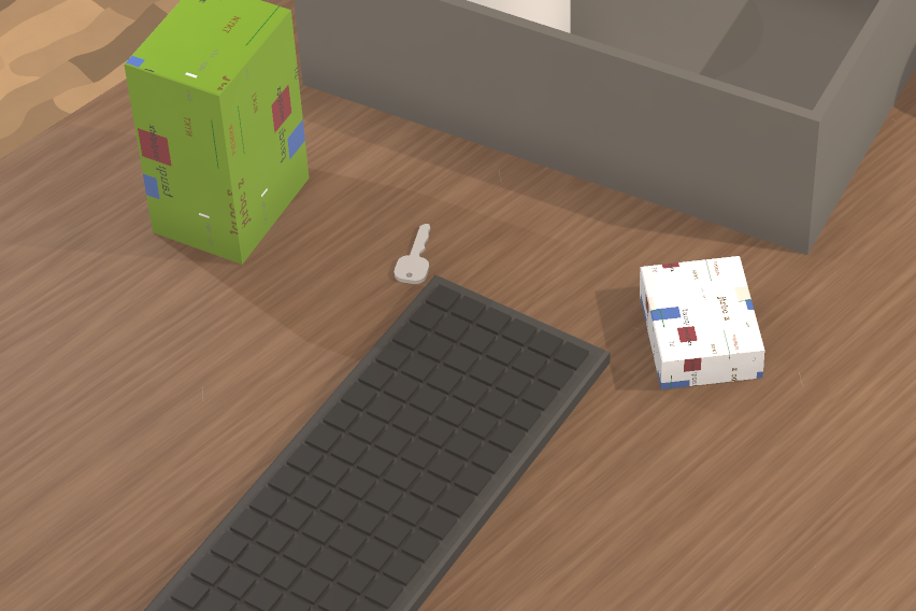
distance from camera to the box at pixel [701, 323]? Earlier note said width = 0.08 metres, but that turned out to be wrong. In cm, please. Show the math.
Actual size ≈ 6.7 cm
Endpoints: (648, 328), (754, 316)
Apparent size = √((754 − 648)² + (328 − 316)²) = 107 px
Focal length ≈ 2570 px
Depth = focal length × actual size ÷ apparent size = 2570 × 6.7 ÷ 107 = 160.9 cm
